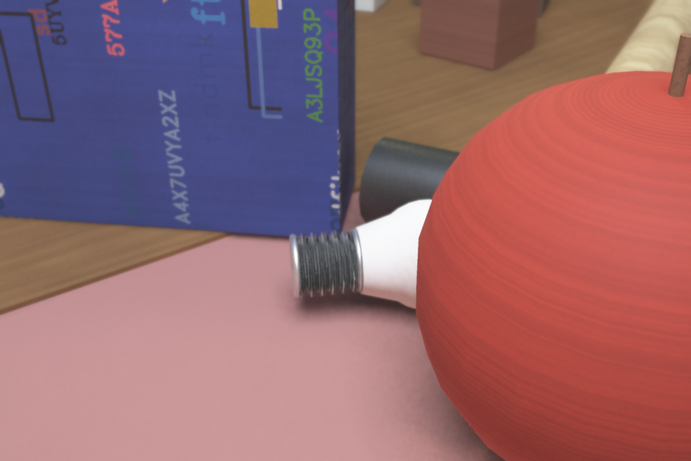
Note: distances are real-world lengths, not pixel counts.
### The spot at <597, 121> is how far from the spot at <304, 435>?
About 91 millimetres.

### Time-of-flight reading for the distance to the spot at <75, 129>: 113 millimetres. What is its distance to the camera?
Depth: 113 millimetres.

